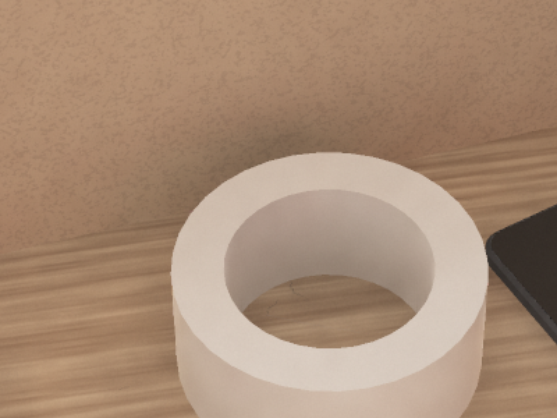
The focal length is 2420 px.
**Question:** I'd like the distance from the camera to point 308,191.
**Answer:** 0.895 m.

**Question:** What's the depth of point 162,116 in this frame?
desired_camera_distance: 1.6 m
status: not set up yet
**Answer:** 0.912 m.

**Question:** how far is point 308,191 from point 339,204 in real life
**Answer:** 0.014 m.

